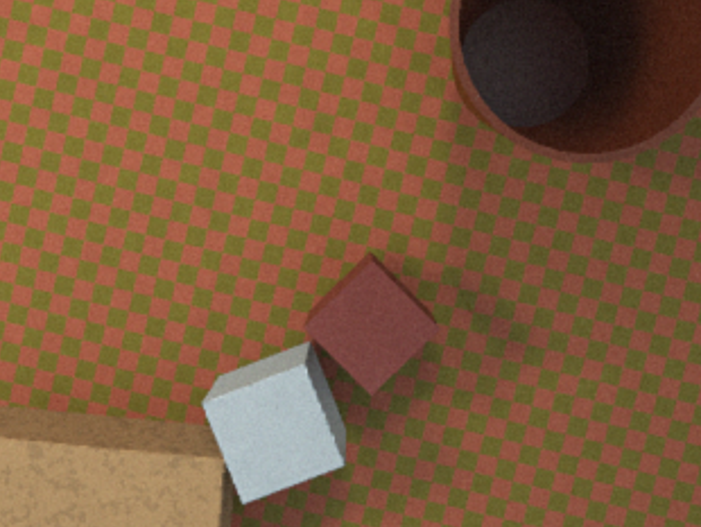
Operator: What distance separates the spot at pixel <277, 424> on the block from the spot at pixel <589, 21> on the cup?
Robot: The distance is about 20.8 cm.
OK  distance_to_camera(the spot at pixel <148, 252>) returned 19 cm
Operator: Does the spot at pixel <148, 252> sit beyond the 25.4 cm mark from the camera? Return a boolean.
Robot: false
